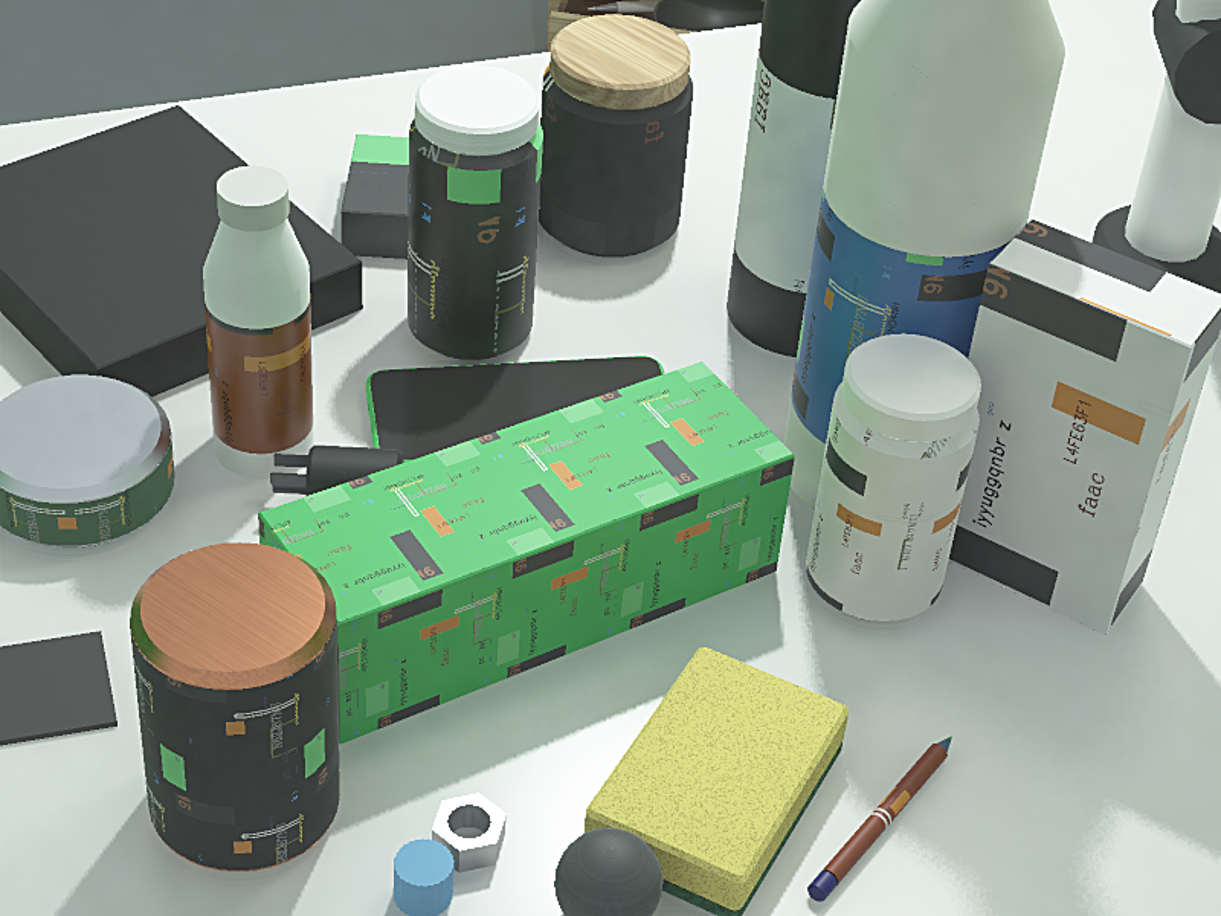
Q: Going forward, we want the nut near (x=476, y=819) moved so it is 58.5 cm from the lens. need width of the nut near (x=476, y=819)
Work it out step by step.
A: Depth ≈ 87.2 cm
Edges: (432, 840), (504, 825)
Apparent size = sqrt((504 - 432)^2 + (840 - 825)^2) = 74 px
Focal length ≈ 2270 px
Physical size = depth * apparent size / focal length = 87.2 * 74 / 2270 = 2.8 cm
